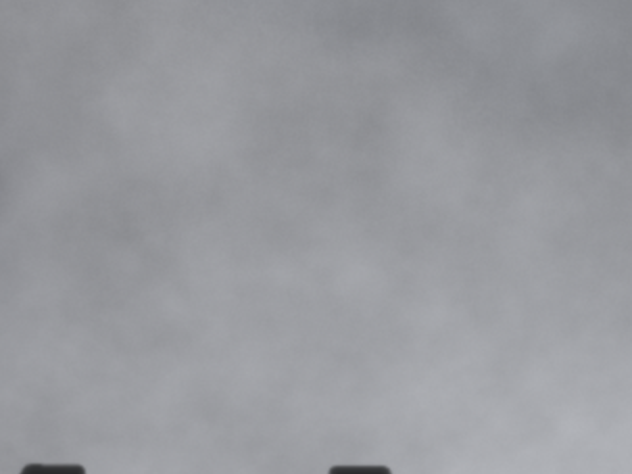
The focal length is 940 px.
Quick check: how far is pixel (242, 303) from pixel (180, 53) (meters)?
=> It comes to 0.098 m.
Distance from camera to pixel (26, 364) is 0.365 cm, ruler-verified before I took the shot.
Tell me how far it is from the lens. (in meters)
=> Roughly 0.365 m. The 0.365 cm figure must have the wrong number or unit.
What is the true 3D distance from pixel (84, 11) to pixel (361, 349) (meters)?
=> Roughly 0.162 m.
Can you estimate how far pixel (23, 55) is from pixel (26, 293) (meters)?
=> Around 0.091 m, point to point.
